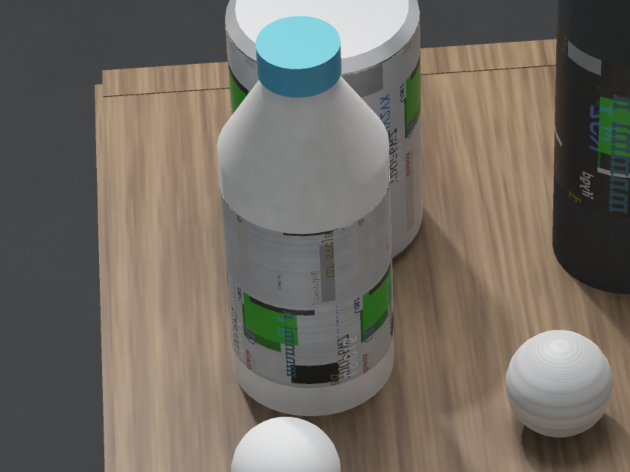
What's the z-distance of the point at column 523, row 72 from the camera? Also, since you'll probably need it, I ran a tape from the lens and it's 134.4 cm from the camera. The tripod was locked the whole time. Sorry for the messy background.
134.4 cm, going by the figure you gave.
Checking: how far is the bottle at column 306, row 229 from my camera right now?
113.3 cm from the camera.
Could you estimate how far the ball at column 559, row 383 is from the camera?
Depth: 115.6 cm.
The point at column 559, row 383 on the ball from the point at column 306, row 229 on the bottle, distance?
I get 11.1 cm.
